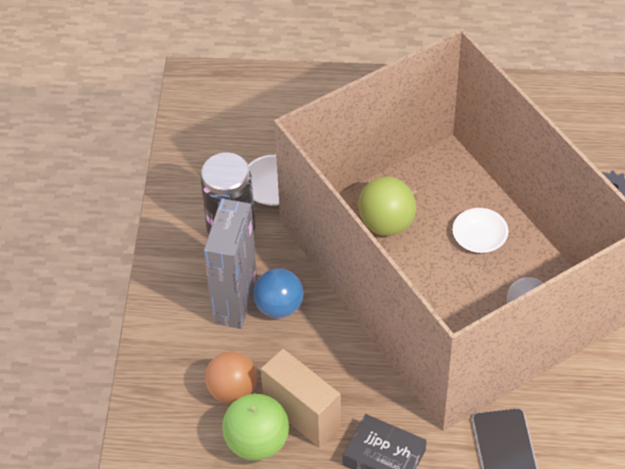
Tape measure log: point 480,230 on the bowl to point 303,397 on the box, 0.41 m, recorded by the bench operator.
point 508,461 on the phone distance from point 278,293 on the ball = 0.37 m
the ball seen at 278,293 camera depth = 2.06 m
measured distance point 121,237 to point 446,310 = 1.26 m
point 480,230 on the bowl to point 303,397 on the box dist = 0.41 m
